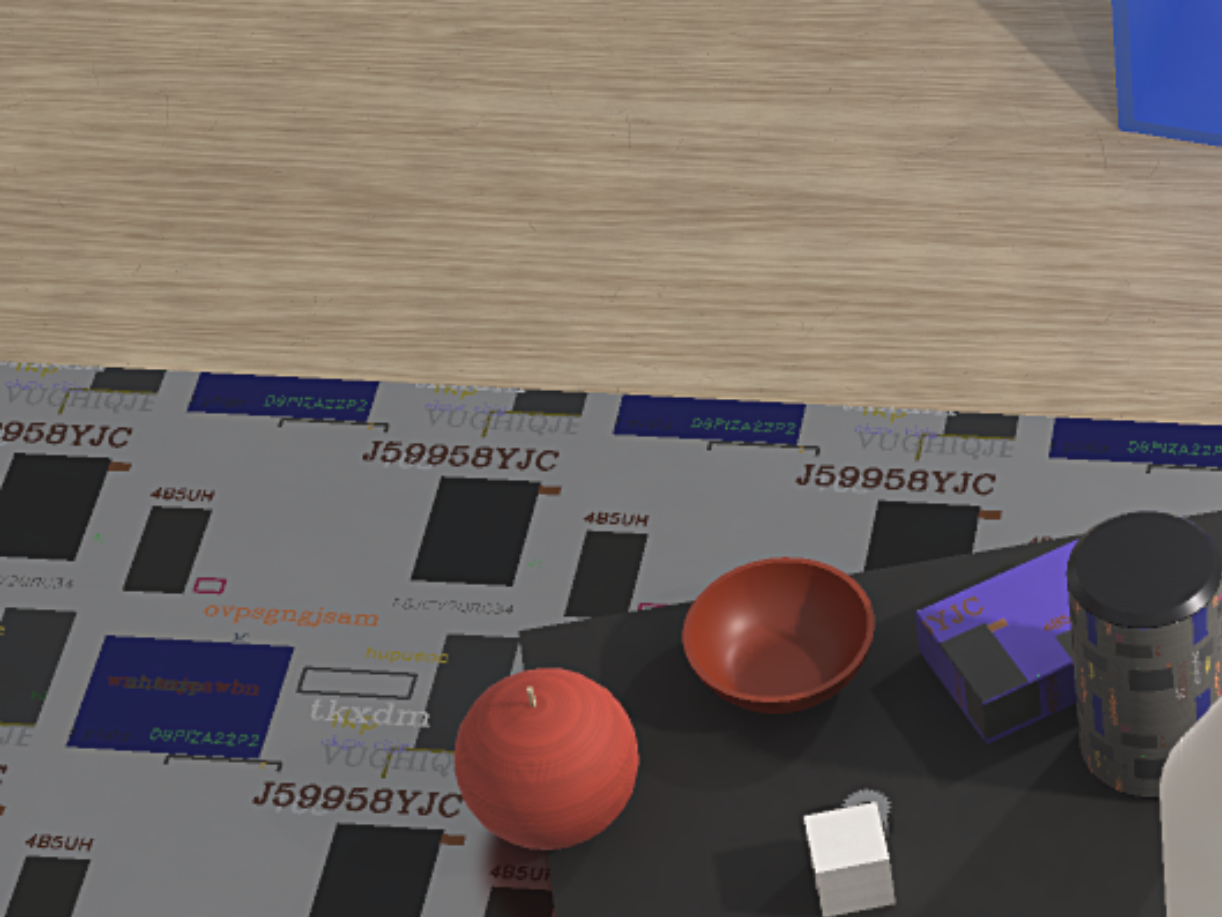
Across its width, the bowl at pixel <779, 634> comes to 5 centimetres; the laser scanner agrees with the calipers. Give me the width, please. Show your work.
True size = 5.0 cm (given)
There's nothing to calculate: the width is 5.0 cm.
